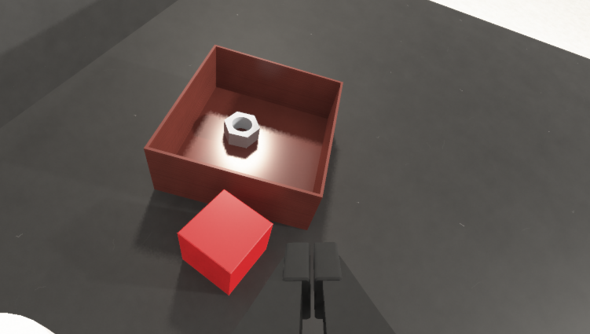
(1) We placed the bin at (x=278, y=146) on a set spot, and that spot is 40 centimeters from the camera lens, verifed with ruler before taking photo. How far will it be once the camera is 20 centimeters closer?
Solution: 20 centimeters
